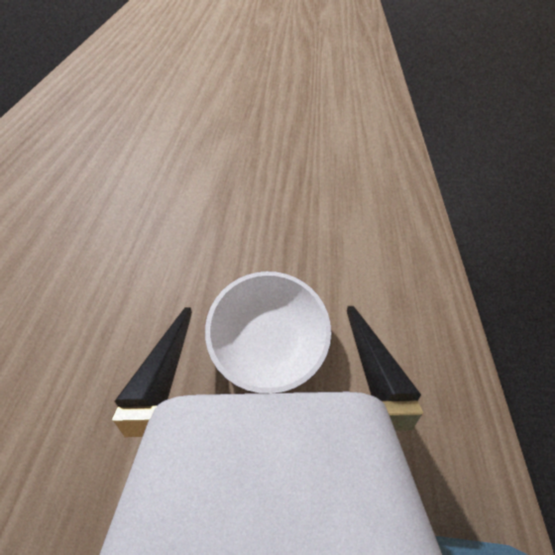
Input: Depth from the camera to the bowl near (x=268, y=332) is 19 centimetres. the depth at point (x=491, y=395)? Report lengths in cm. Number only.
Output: 18
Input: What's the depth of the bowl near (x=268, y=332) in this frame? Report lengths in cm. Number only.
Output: 19
